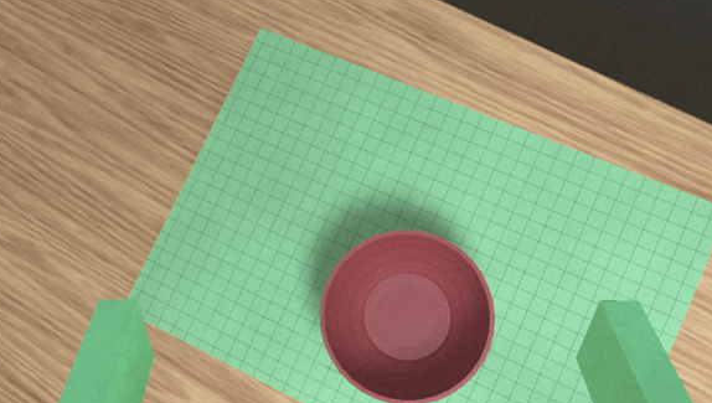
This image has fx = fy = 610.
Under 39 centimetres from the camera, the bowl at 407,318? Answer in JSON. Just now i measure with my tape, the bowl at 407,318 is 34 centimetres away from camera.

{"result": true}

